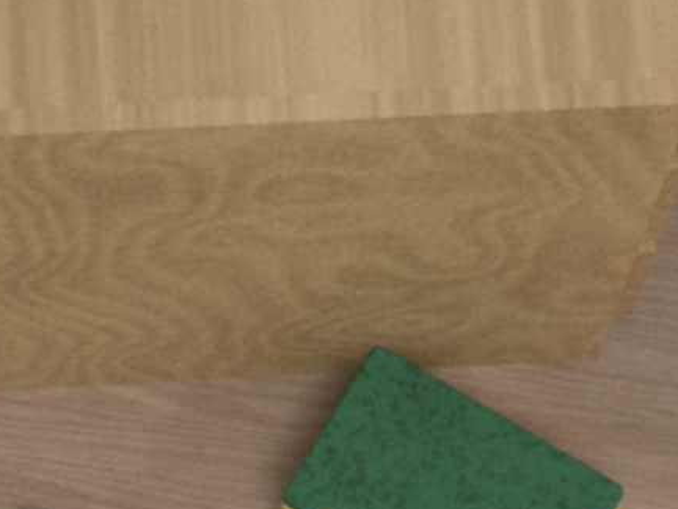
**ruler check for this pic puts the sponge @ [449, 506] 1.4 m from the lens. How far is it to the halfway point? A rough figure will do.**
It works out to 0.7 m.

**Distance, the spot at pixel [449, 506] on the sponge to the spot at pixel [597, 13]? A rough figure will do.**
Straight line: 0.2 m.

